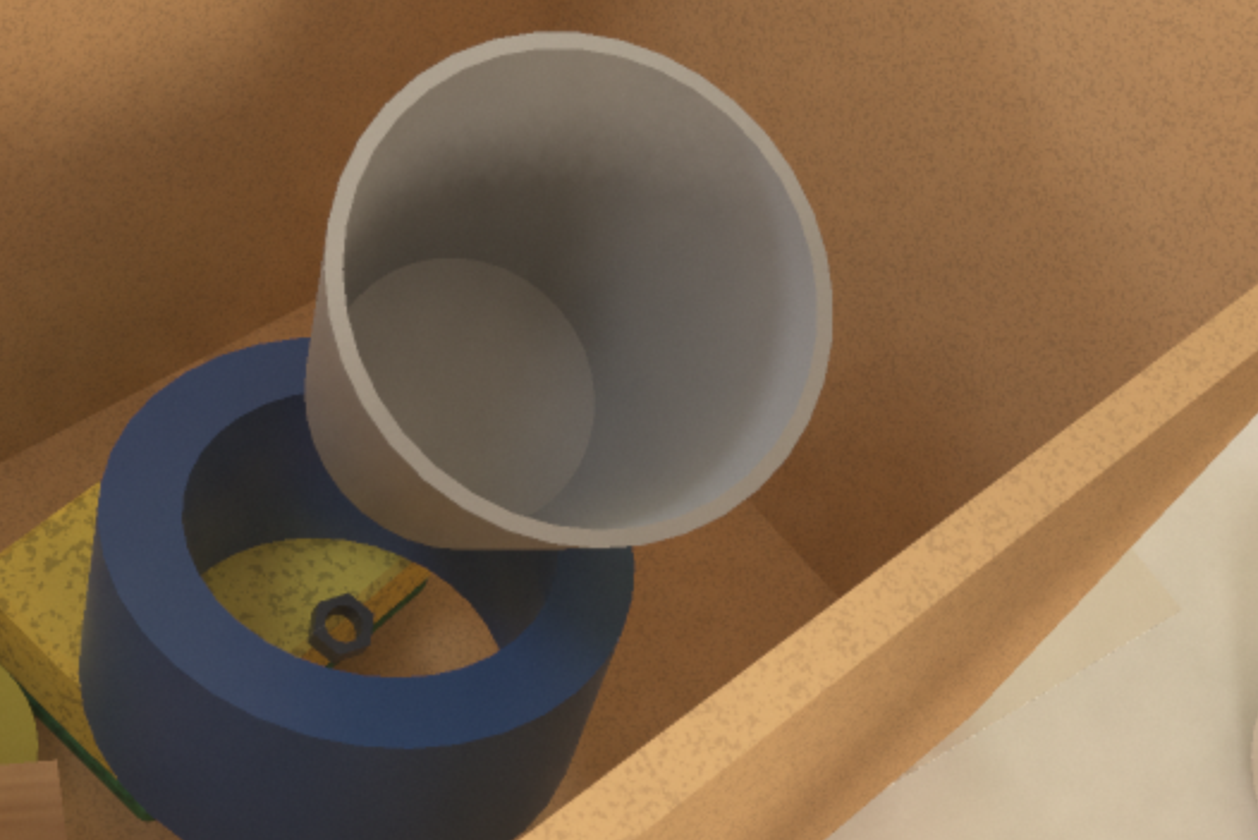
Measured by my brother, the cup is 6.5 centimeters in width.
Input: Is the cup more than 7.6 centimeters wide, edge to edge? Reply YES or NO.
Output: NO.
